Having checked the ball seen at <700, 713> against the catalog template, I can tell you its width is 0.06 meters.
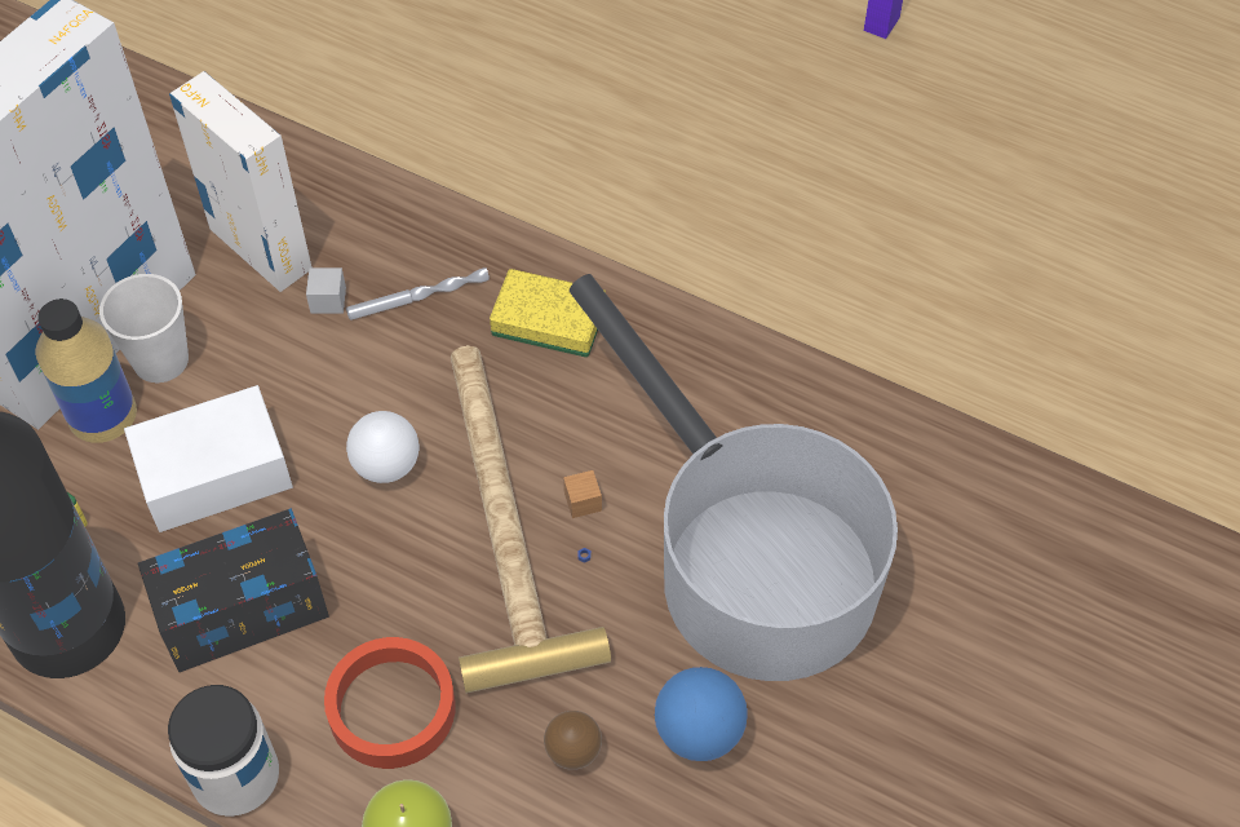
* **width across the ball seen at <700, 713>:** 0.06 meters
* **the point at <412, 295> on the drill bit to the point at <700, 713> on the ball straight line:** 0.44 meters
